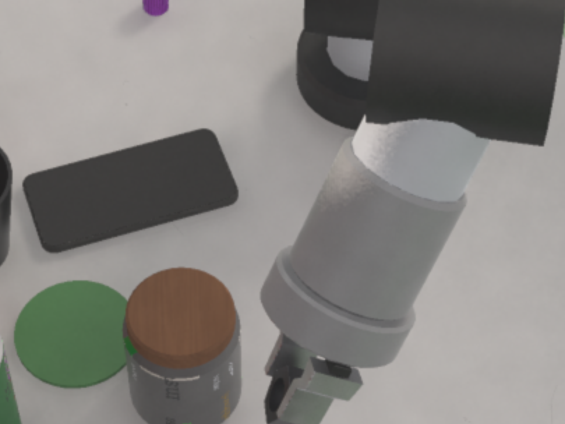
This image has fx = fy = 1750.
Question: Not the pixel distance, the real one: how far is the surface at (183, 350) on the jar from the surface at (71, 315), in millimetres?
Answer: around 154 millimeters

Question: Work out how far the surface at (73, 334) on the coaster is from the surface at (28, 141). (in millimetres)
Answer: around 179 millimeters

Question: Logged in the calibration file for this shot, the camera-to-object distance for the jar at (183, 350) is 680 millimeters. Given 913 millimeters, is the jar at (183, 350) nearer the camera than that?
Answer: yep

